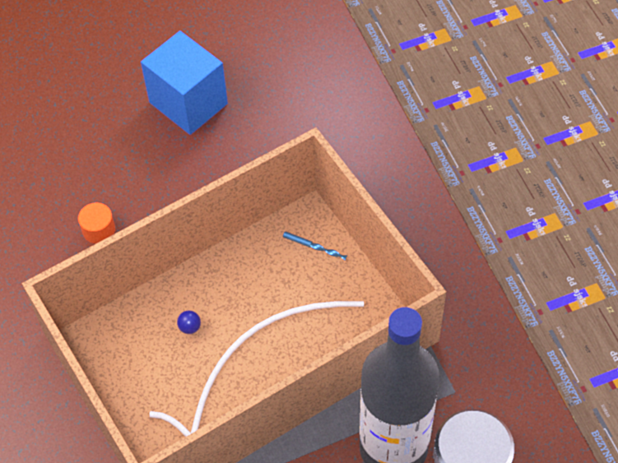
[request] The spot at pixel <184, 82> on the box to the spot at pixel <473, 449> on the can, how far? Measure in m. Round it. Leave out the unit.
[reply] 0.6
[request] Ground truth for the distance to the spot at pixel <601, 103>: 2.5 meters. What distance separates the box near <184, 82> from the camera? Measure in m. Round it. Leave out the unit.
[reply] 1.6
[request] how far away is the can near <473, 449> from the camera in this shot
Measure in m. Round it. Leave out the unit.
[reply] 1.4
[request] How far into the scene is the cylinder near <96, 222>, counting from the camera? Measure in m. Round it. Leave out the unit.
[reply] 1.6
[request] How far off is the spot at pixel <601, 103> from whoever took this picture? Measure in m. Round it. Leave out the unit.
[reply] 2.5
